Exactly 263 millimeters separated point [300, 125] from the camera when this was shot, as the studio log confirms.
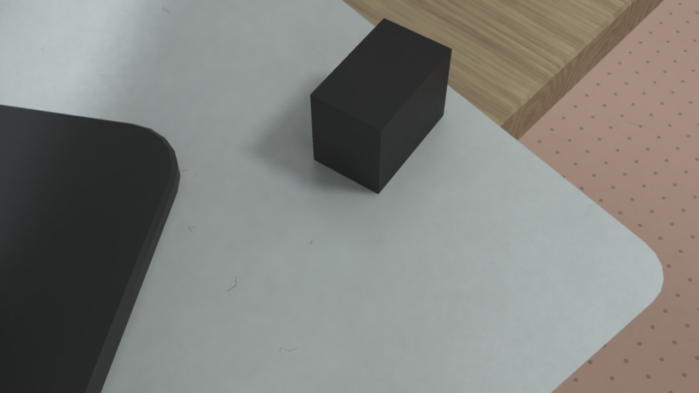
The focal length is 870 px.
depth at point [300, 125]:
263 millimeters
